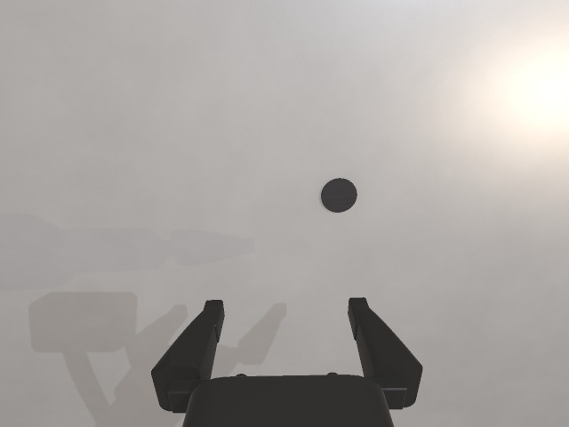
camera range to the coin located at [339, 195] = 22 cm.
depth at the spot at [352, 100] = 20 cm.
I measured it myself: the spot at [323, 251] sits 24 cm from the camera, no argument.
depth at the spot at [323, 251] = 24 cm.
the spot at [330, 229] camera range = 23 cm.
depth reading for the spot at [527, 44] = 19 cm.
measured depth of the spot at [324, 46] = 19 cm.
